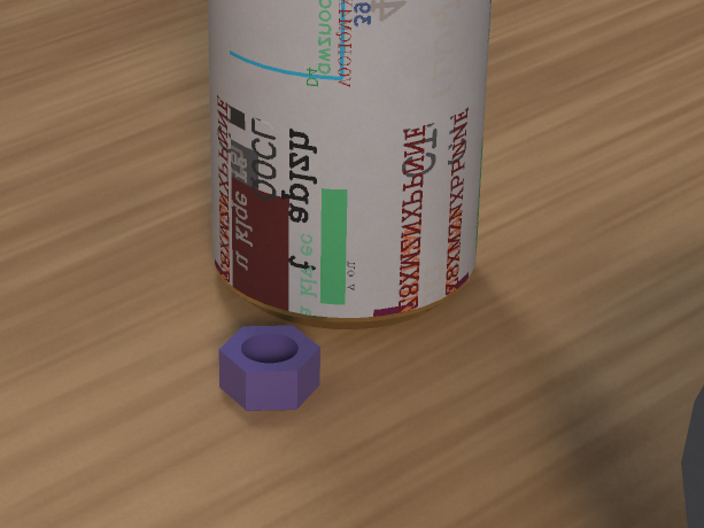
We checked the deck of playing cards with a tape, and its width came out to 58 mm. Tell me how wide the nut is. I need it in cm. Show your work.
Depth ≈ 35.5 cm
Edge pixels: (219, 367), (319, 367)
Size in pixels = 319 − 219 = 100 px
Focal length ≈ 1950 px
Actual size = depth × size in pixels / focal length = 35.5 × 100 / 1950 = 1.8 cm
